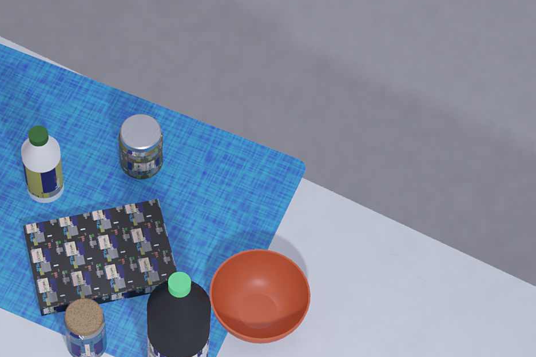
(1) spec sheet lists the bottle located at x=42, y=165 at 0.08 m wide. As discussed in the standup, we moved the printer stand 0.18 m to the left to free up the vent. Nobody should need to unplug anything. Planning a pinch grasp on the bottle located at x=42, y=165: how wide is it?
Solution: 0.08 m
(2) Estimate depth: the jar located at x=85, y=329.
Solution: 2.97 m
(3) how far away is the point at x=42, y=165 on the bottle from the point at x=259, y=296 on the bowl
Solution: 0.54 m
